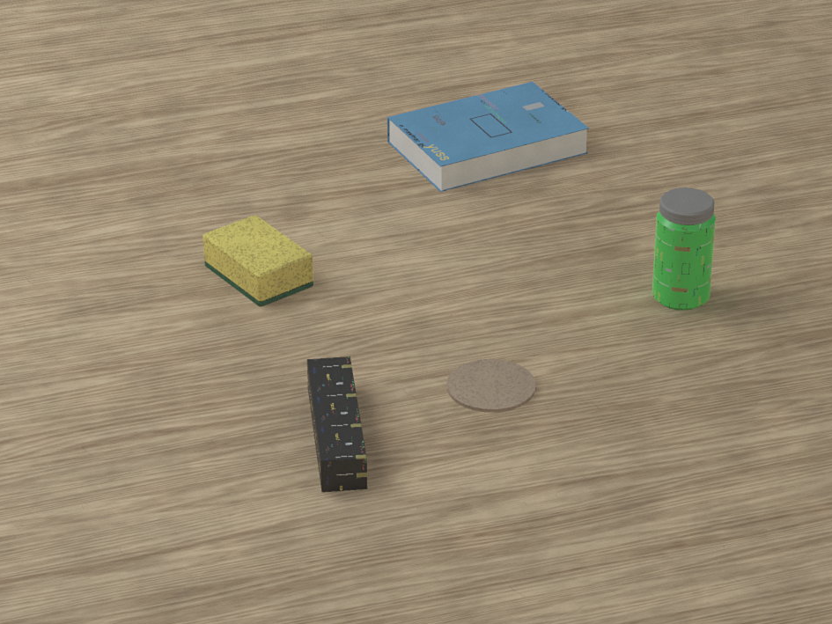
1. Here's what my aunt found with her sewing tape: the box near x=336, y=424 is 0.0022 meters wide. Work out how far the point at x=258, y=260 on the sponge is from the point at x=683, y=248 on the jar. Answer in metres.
0.45 meters
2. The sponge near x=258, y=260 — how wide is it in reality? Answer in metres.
0.08 meters
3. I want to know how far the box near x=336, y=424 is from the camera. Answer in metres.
2.34 meters
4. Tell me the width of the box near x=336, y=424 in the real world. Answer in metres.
0.0022 meters can't be right. It looks like about 0.05 meters.
